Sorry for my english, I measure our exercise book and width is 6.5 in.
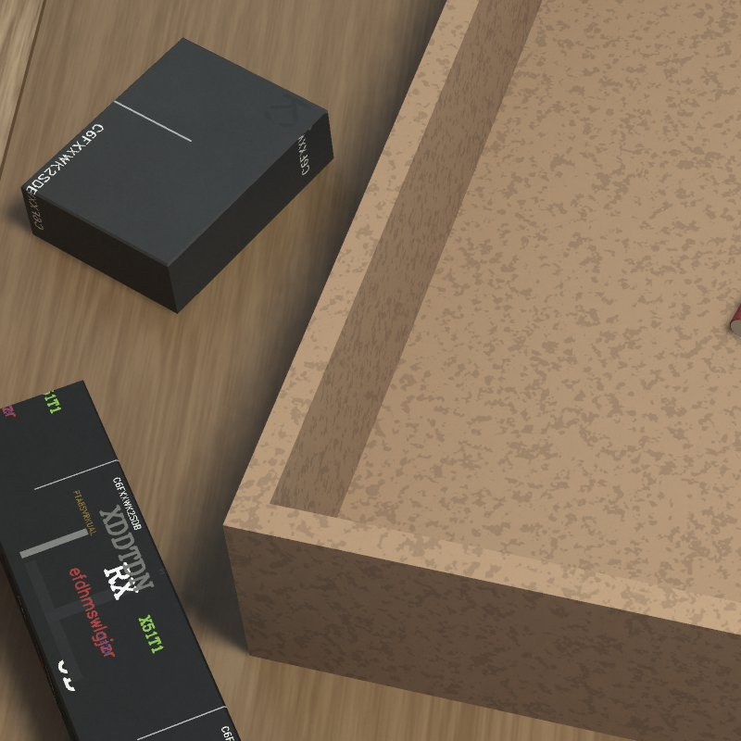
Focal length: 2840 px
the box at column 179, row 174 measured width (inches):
3.9
